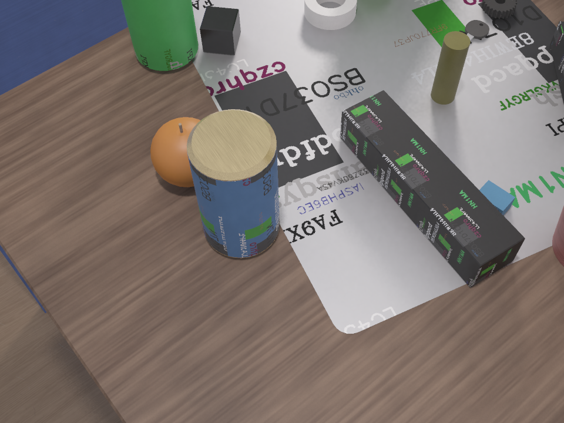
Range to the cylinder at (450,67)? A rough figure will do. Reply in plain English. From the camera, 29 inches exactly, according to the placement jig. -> It's 29 inches away.
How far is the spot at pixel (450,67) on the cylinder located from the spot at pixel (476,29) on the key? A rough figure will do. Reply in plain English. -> It comes to 5 inches.
